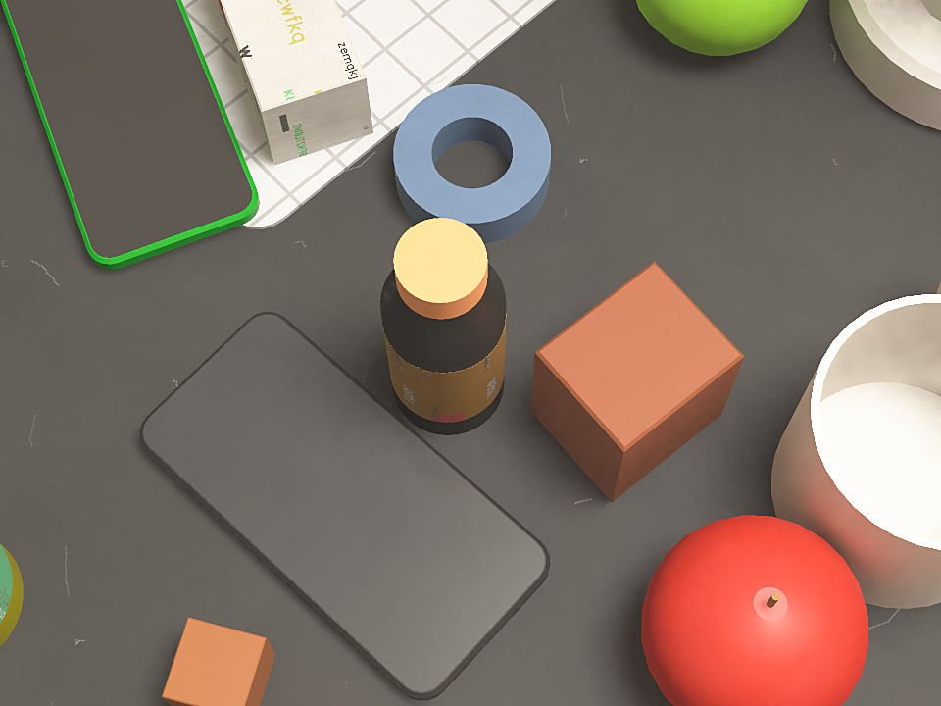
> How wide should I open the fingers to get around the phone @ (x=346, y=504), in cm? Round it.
7 cm
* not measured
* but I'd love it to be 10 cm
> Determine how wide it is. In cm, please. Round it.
7 cm
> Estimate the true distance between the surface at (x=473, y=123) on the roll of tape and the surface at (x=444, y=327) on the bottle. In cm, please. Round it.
14 cm
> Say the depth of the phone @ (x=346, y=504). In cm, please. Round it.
59 cm
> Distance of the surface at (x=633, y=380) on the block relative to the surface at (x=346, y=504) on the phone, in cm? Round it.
12 cm
